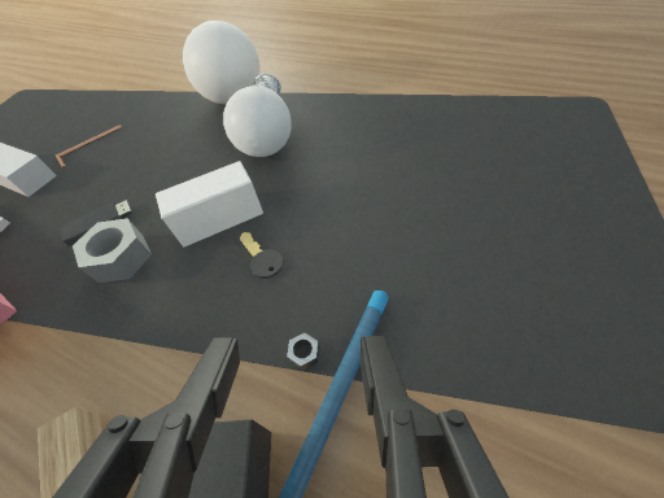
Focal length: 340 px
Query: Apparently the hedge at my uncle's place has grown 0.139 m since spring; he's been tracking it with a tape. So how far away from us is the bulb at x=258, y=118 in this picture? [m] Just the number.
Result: 0.259
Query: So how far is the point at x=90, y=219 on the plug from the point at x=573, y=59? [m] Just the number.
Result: 0.476
